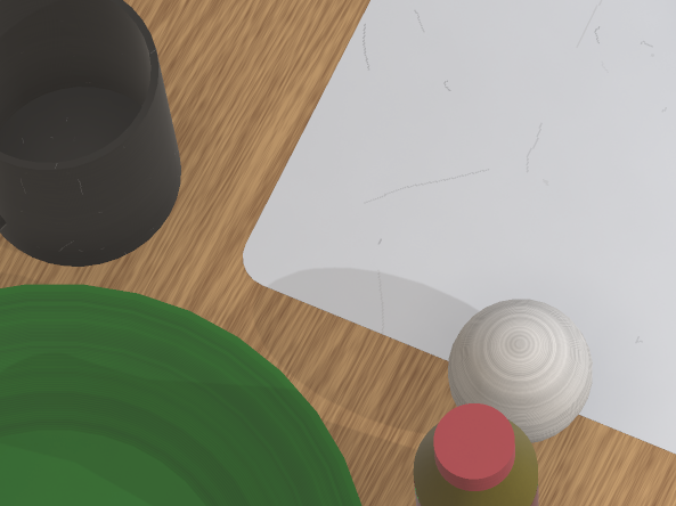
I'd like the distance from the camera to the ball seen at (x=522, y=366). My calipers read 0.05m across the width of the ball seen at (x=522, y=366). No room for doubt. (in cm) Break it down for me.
Physical size = 5.0 cm (from the question)
Endpoints: (459, 334), (587, 397)
Apparent size = √((587 − 459)² + (397 − 334)²) = 143 px
Focal length ≈ 3630 px
Distance from the camera = focal length × physical size ÷ apparent size = 3630 × 5.0 ÷ 143 = 126.9 cm
